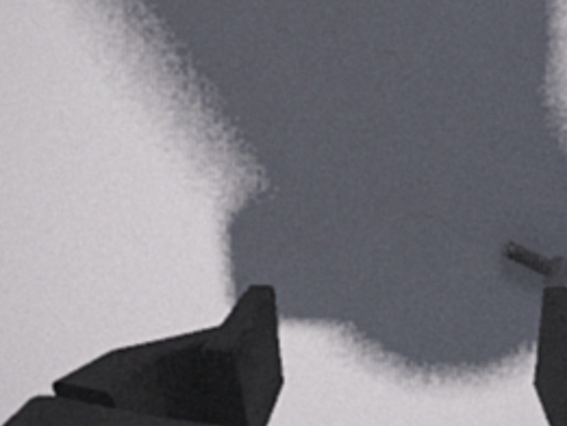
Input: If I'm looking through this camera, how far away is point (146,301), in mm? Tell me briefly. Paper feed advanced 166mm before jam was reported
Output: It's about 167mm away.
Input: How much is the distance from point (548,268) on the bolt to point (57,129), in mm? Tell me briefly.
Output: Roughly 157mm in a straight line.
